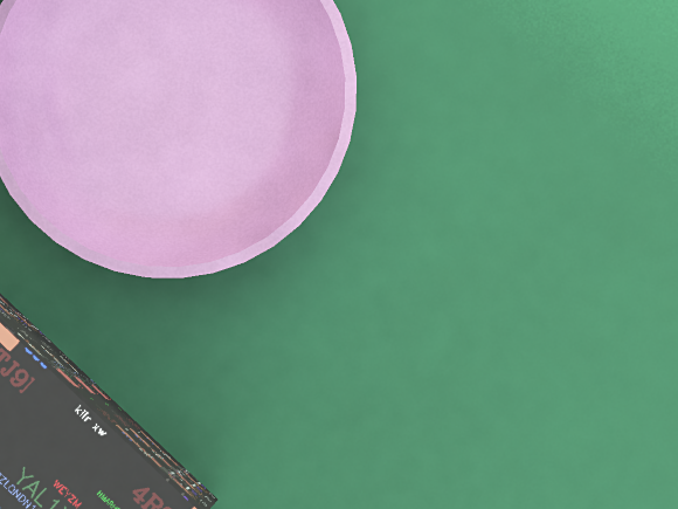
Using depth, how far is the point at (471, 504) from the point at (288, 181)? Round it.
10 cm
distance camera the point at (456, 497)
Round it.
72 cm
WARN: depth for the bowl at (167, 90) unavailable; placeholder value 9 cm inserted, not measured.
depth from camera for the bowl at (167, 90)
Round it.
72 cm
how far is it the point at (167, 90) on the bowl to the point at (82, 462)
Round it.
20 cm
